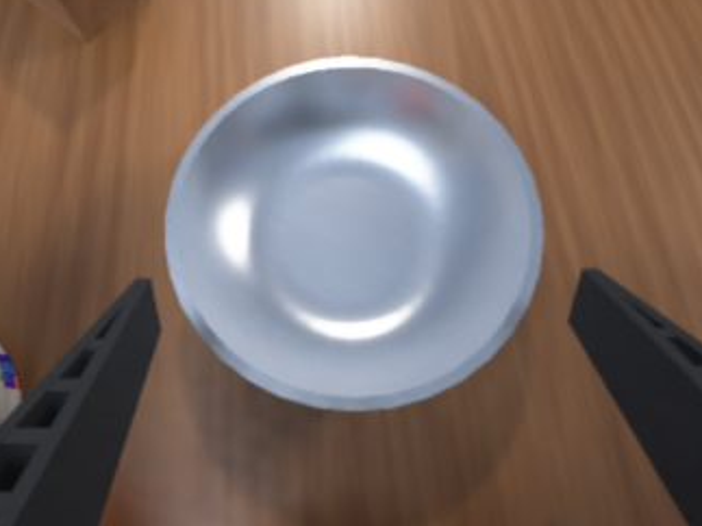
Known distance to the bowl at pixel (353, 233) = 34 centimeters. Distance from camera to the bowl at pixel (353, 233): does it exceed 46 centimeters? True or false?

false

